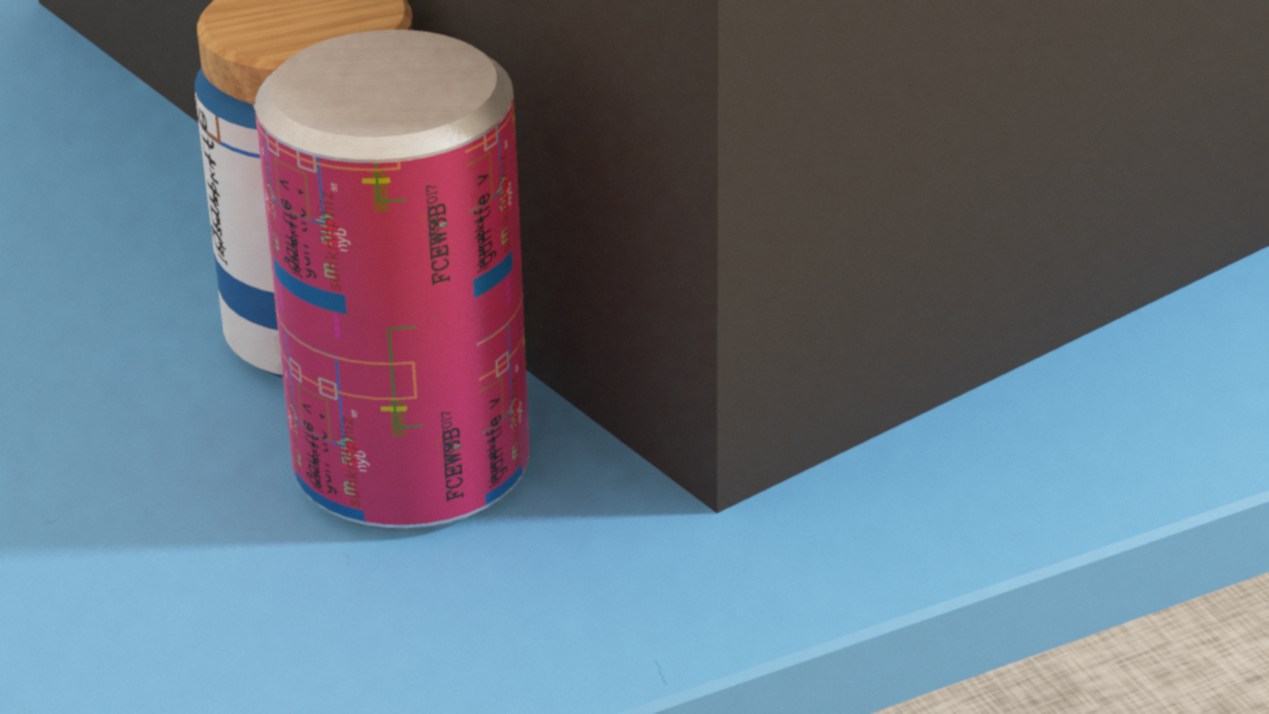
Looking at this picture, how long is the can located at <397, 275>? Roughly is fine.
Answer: Roughly 5 inches.
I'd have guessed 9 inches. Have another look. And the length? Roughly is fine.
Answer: About 5 inches, I think.
